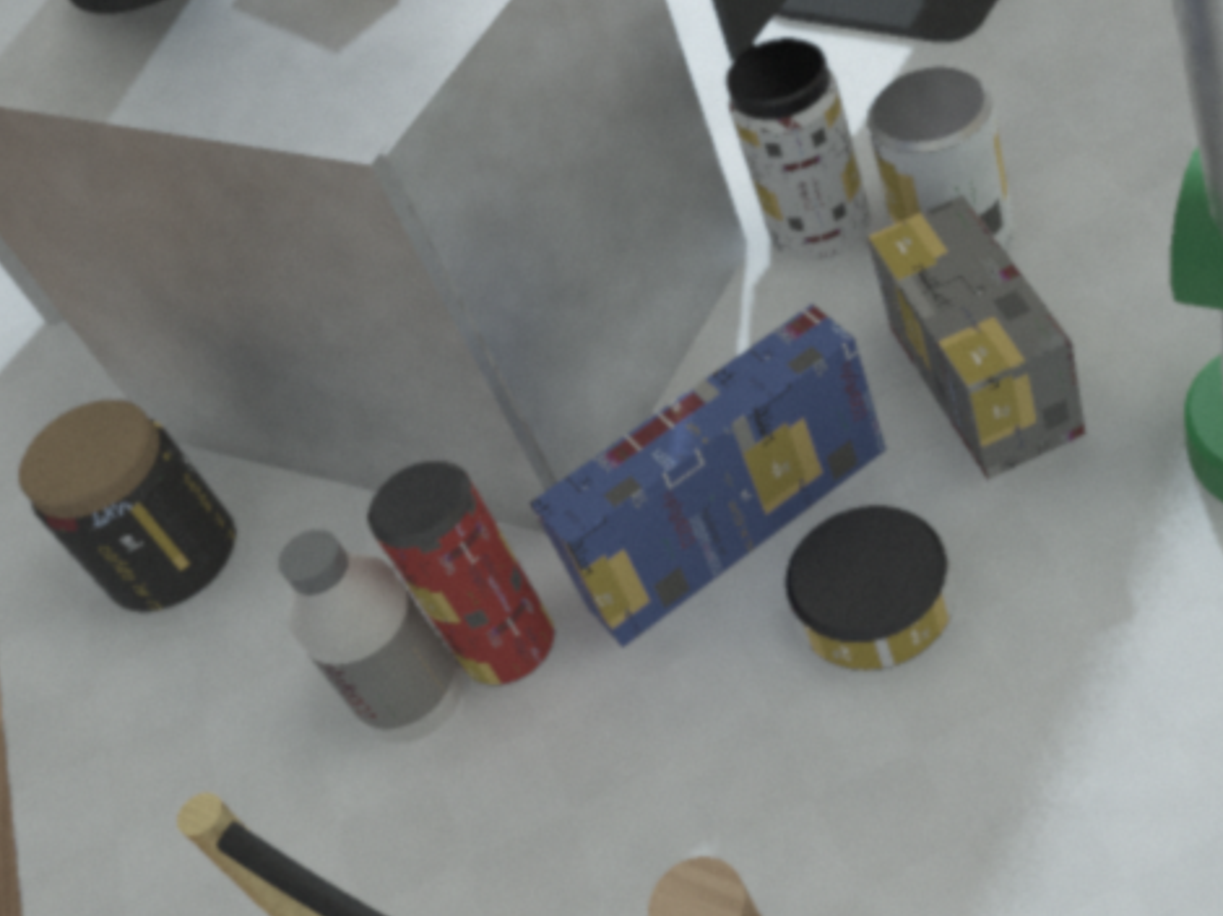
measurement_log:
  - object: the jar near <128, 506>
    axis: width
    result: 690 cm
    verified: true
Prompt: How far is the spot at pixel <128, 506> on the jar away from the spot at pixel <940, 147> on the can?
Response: 48 cm.

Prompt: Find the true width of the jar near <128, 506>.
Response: It looks closer to 8 cm, so I'd double-check that 690 cm.

